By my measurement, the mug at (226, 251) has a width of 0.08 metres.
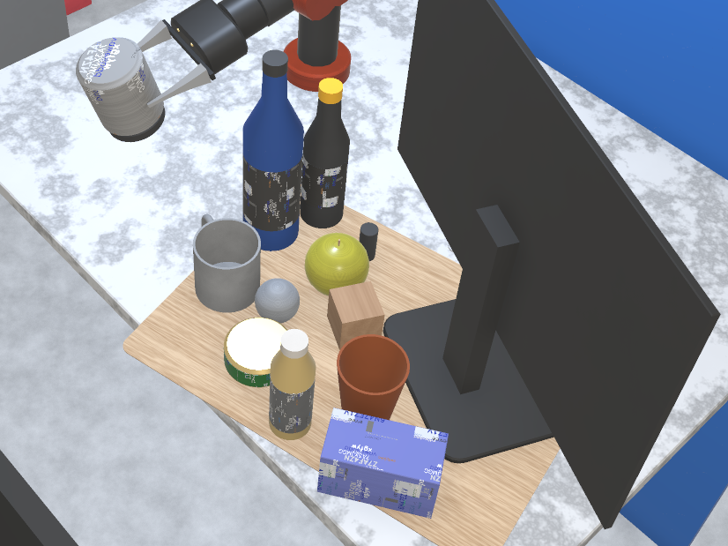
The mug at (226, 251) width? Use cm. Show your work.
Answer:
Real span ≈ 8.0 cm (your figure)
So the width is 8.0 cm.
